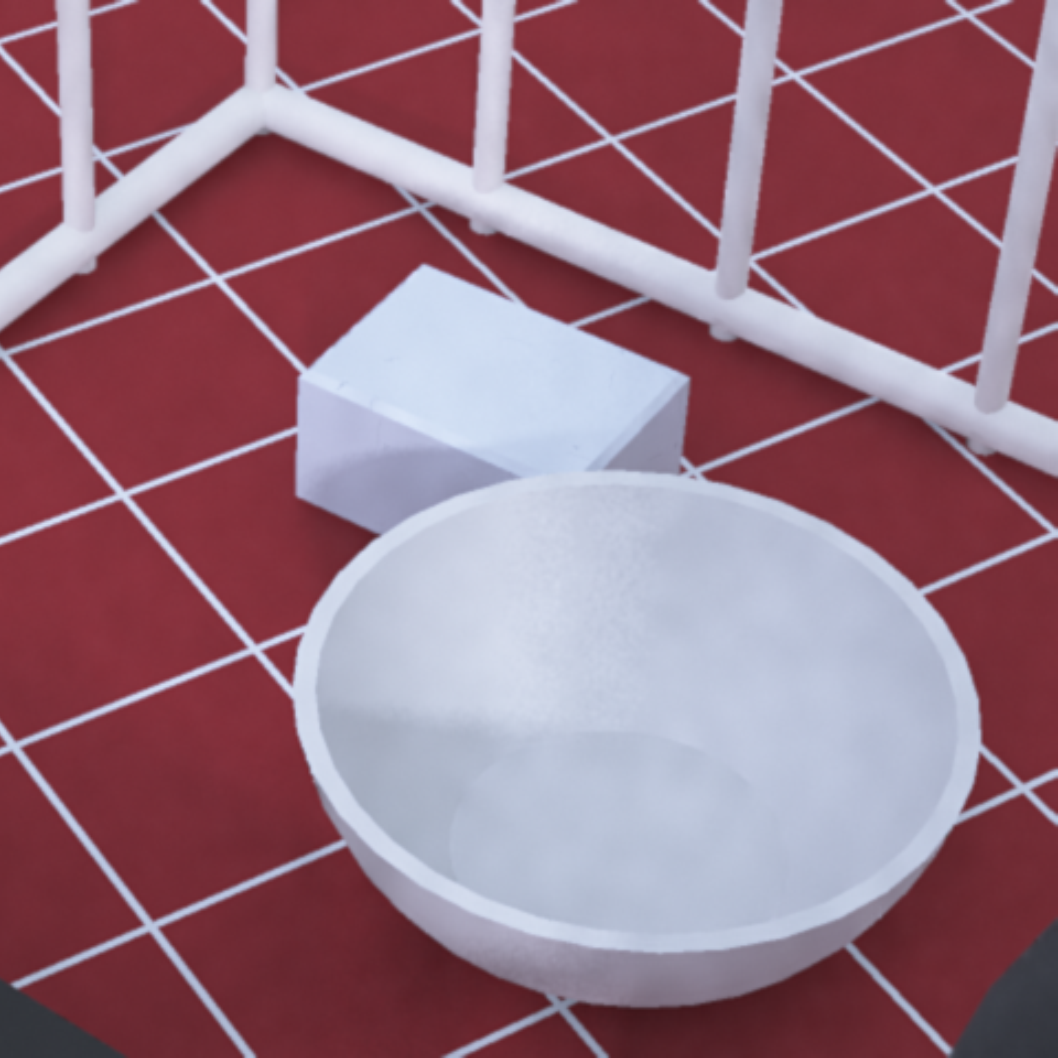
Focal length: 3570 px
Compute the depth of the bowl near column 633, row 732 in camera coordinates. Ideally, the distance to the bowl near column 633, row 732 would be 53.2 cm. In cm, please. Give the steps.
Physical size ≈ 9.0 cm
Endpoints: (300, 738), (979, 738)
Size in the image = 979 - 300 = 679 px
Depth = focal length * physical size / size in the image = 3570 * 9.0 / 679 = 47.3 cm
